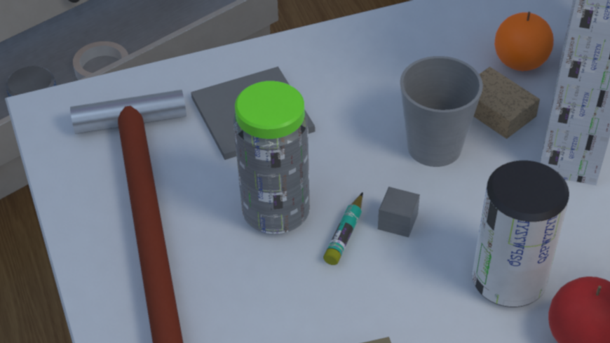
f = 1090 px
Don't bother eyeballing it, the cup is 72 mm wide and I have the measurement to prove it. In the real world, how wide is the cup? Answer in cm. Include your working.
Real size ≈ 7.2 cm (your figure)
Answer: 7.2 cm
